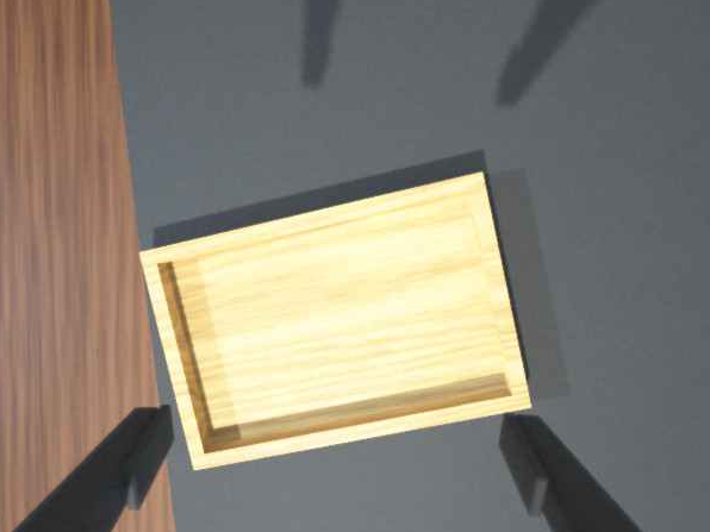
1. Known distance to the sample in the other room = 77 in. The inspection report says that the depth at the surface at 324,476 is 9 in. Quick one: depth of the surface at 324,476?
9 in
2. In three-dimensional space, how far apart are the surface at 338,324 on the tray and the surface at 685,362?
6 in
